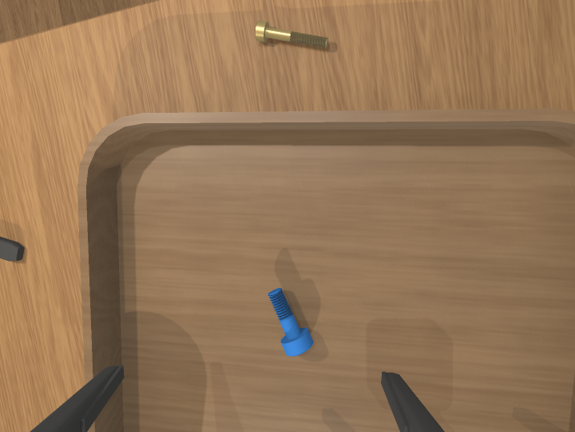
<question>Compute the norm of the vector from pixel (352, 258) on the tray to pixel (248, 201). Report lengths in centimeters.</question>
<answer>approximately 7.5 centimetres</answer>
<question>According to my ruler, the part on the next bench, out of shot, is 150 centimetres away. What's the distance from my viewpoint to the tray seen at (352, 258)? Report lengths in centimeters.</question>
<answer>approximately 23.6 centimetres</answer>
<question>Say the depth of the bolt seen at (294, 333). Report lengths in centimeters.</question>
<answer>approximately 23.2 centimetres</answer>
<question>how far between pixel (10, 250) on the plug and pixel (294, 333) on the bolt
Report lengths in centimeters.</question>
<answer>approximately 21.2 centimetres</answer>
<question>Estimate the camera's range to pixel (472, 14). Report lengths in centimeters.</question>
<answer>approximately 21.5 centimetres</answer>
